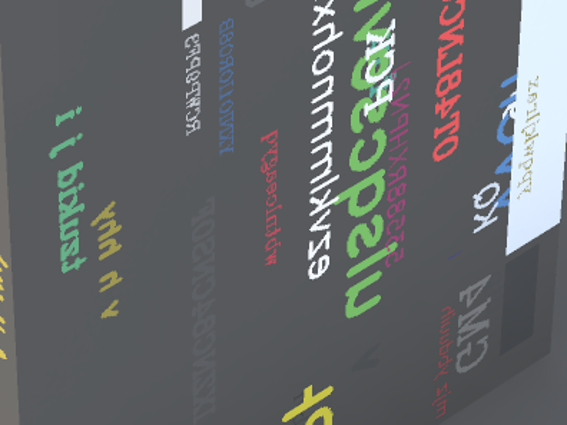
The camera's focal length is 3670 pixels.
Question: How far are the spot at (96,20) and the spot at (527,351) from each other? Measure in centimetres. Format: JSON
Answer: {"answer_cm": 10.8}

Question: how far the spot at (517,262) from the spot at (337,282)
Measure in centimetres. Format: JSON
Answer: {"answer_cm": 3.3}

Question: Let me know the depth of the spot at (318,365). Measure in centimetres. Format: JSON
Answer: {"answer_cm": 41.7}

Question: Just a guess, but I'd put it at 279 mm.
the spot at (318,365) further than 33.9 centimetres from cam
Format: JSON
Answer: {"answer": true}

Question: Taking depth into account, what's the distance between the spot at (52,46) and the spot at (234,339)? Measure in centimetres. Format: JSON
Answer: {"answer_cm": 5.8}

